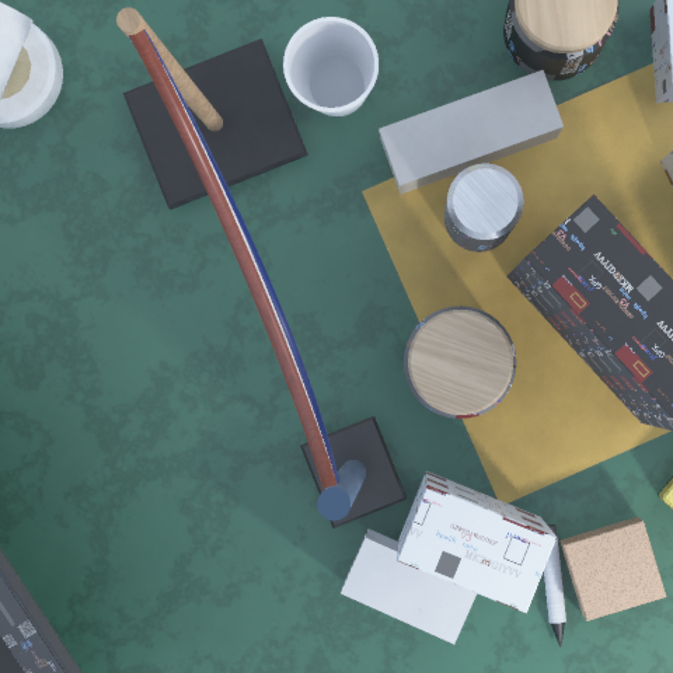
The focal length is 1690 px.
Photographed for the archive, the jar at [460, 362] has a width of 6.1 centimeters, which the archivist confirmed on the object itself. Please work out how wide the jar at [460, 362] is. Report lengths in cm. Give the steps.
Physical span = 6.1 cm (your figure)
So the width is 6.1 cm.
